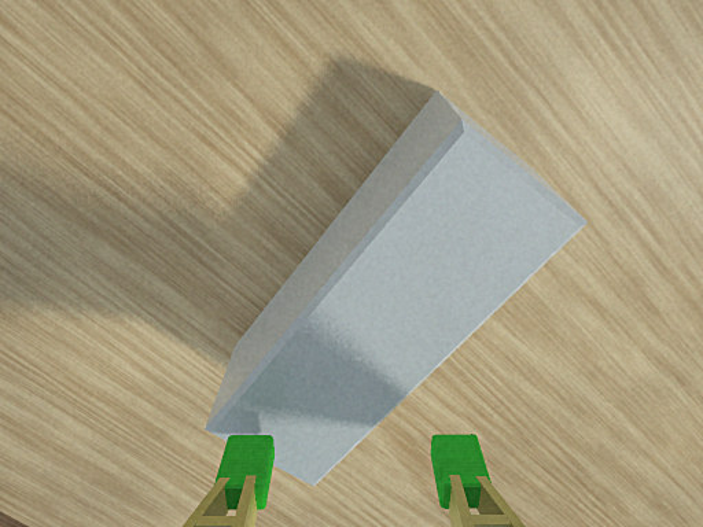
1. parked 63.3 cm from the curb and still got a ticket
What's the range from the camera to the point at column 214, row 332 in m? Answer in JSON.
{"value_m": 0.157}
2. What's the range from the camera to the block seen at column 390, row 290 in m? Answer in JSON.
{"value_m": 0.107}
